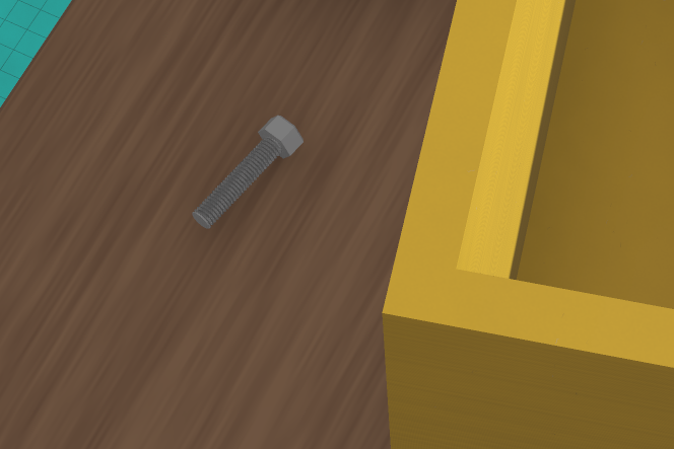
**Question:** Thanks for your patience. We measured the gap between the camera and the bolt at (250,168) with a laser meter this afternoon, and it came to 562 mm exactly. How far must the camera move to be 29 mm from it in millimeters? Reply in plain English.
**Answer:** That would be 533 mm.

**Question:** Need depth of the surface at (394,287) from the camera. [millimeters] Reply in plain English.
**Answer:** That's 378 mm.

